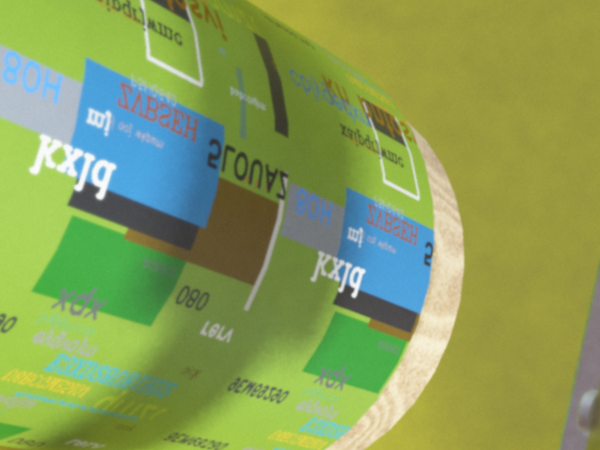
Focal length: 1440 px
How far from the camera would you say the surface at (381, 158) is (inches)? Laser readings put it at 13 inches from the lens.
13
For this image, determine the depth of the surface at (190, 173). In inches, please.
10.5
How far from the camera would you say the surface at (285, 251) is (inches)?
11.6
